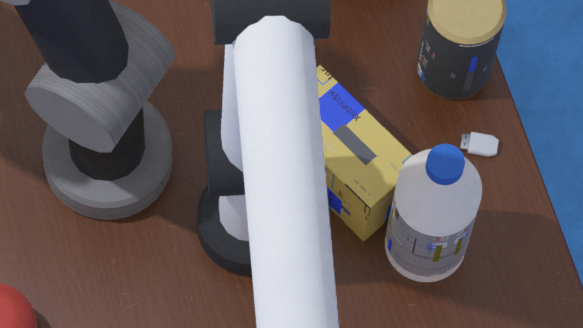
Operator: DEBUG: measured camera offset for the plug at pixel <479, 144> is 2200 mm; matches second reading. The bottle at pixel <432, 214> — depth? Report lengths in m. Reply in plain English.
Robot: That's 2.02 metres.
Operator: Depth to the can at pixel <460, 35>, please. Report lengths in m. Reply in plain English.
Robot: That's 2.11 metres.
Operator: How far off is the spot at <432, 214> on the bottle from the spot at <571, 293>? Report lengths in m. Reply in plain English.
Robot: I get 0.2 metres.
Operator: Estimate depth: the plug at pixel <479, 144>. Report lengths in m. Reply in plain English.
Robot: That's 2.2 metres.
